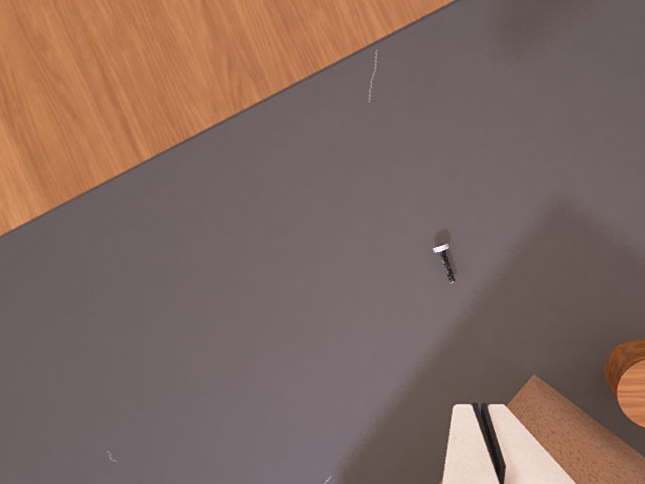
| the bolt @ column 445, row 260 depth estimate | 24.2cm |
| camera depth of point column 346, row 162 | 25.5cm |
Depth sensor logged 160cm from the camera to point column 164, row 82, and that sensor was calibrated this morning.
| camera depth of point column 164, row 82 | 160cm |
